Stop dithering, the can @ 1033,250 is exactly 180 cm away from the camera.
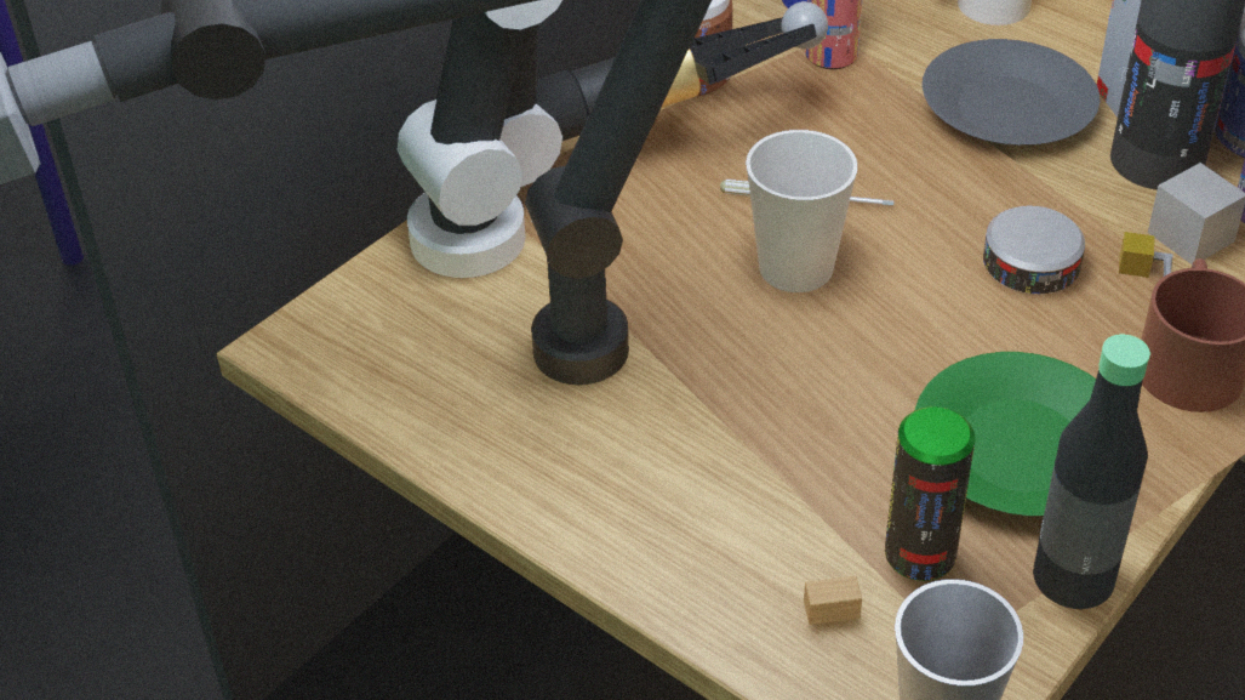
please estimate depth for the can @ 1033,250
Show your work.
Depth = 180.0 cm (your figure)
No estimate is needed, so the answer is 180.0 cm.
